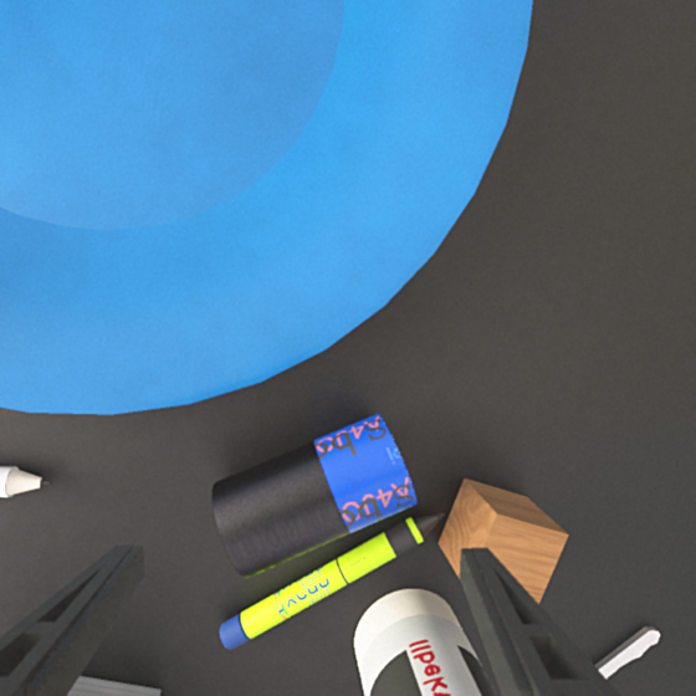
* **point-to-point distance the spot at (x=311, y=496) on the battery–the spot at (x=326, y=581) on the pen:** 51 millimeters
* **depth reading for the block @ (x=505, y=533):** 167 millimeters
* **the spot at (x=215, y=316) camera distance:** 155 millimeters
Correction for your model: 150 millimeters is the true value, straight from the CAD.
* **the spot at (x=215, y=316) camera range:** 150 millimeters
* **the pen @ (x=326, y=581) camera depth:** 175 millimeters
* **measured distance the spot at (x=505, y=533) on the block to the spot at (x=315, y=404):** 77 millimeters
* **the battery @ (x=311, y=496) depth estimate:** 146 millimeters
